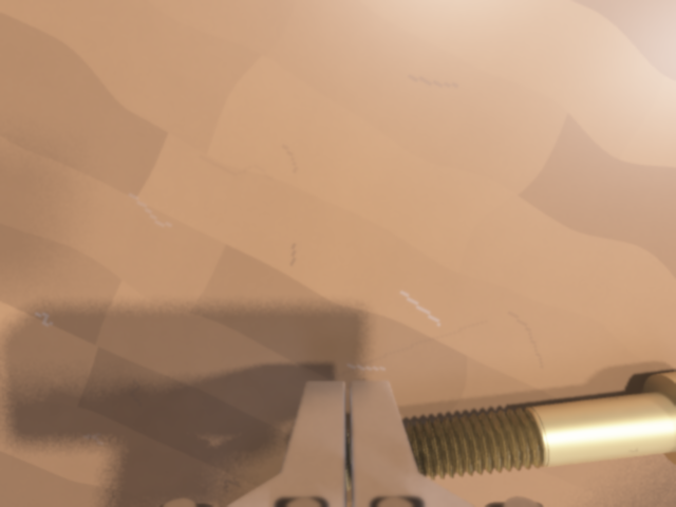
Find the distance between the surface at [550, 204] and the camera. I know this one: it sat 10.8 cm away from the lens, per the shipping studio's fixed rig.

10.8 cm.

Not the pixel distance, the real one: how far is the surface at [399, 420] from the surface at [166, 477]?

7.1 cm.

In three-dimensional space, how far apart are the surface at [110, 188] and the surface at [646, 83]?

11.7 cm.

